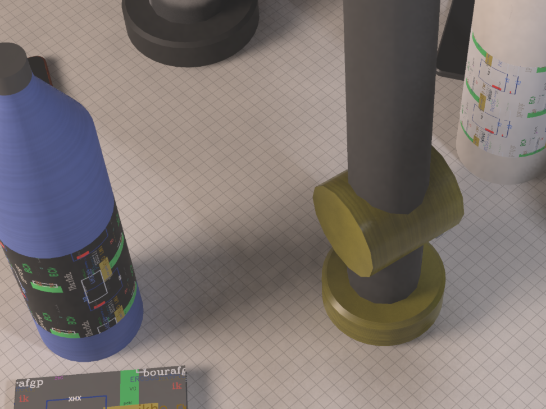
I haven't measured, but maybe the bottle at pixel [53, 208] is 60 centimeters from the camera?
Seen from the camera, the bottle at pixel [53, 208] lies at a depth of 76.9 centimeters.
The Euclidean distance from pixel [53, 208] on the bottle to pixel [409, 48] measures 26 centimeters.
